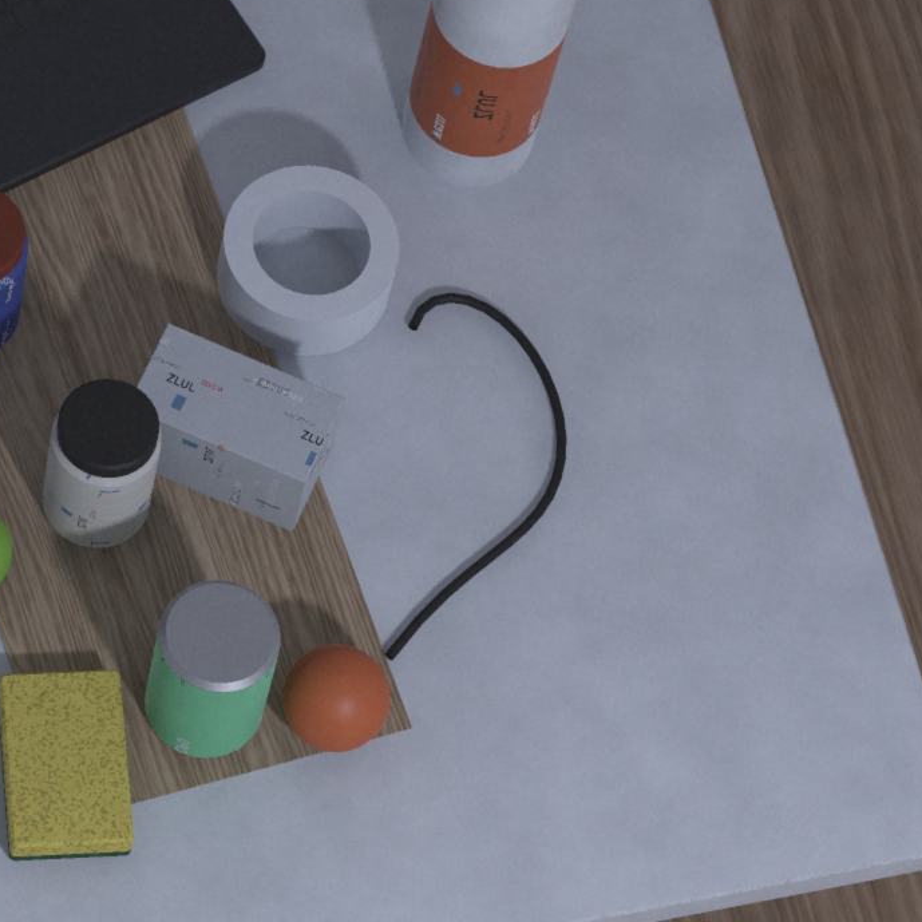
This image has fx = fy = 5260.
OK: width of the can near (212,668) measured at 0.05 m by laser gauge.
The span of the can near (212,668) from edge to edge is 0.05 m.
